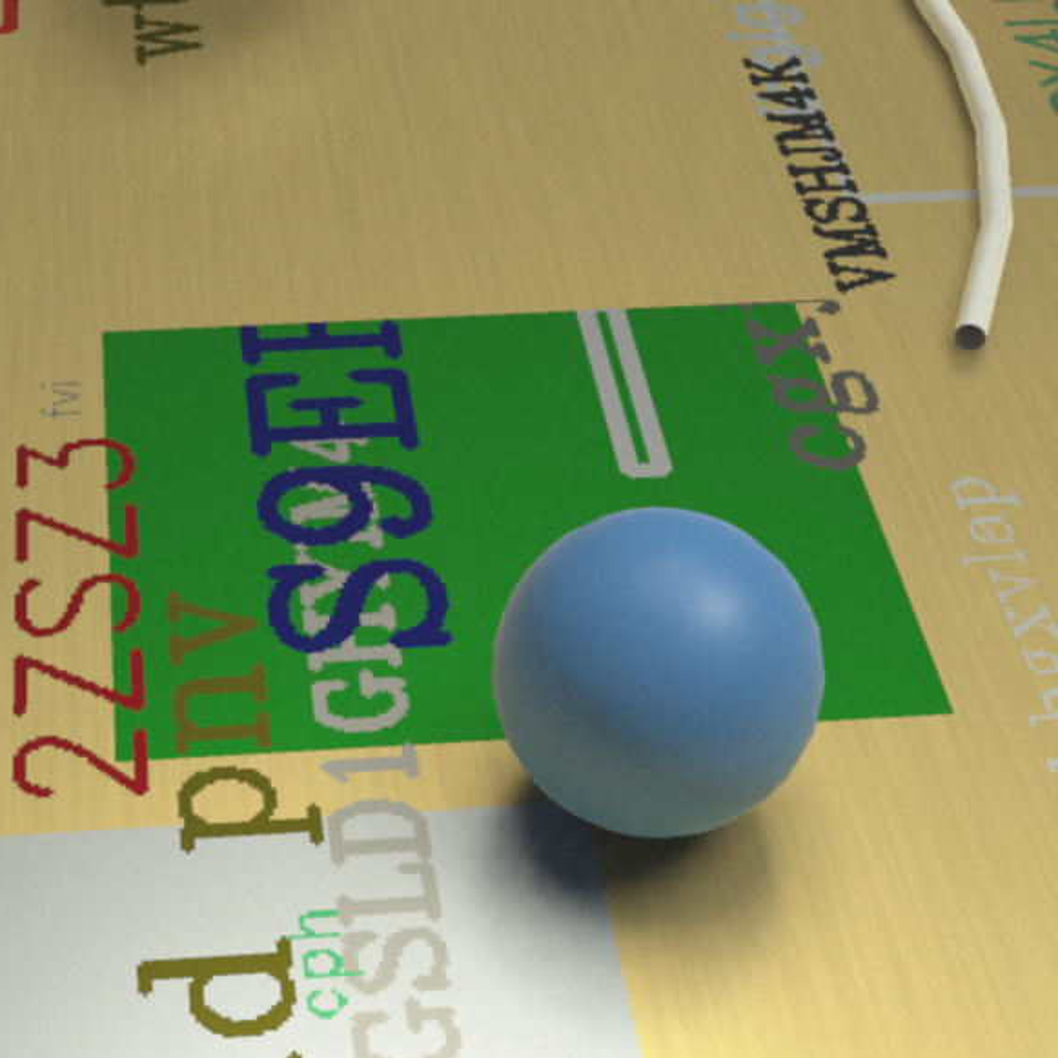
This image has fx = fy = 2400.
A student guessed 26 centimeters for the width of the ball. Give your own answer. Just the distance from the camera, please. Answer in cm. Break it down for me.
True size ≈ 4.1 cm
Edges: (494, 672), (824, 672)
Size in the image = 824 - 494 = 330 px
Depth = focal length * true size / size in the image = 2400 * 4.1 / 330 = 29.8 cm
